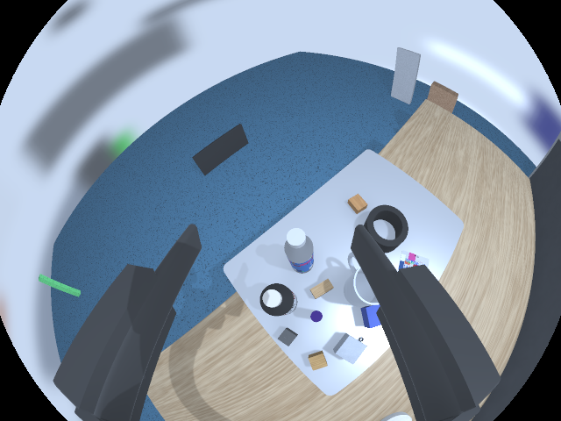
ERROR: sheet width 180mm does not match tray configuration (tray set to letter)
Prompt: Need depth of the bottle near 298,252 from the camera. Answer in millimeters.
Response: 300mm

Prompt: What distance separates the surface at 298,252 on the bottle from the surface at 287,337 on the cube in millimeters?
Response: 190mm

